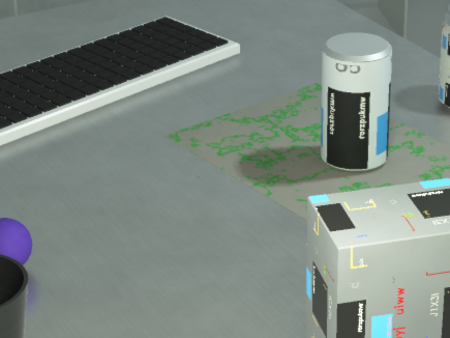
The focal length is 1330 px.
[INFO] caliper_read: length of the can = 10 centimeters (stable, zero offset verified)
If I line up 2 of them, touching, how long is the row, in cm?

20

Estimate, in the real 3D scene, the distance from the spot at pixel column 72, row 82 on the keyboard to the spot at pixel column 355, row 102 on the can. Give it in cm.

26.4

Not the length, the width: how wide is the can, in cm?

4.8

